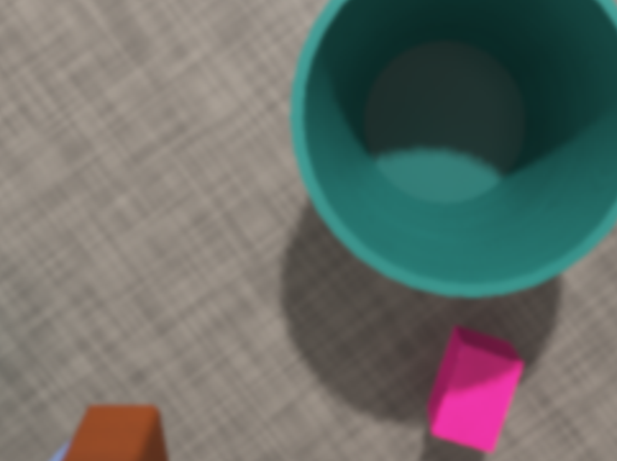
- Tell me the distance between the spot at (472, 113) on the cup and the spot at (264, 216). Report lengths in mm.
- 79 millimeters
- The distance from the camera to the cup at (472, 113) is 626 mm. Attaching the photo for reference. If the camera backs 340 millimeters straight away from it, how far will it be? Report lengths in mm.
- 966 millimeters
